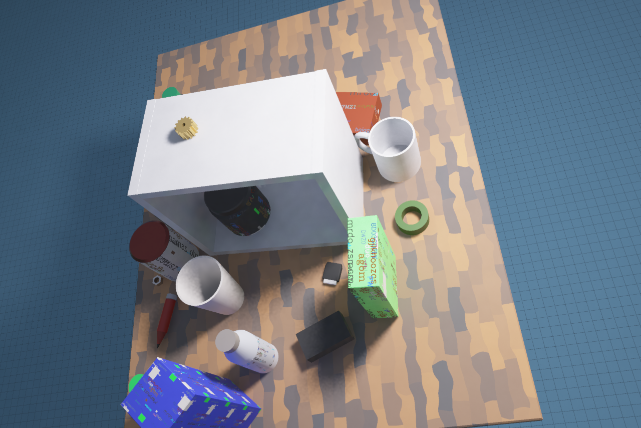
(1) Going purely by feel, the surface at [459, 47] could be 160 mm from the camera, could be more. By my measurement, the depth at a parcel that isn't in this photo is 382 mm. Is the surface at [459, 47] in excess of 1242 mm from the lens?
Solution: yes
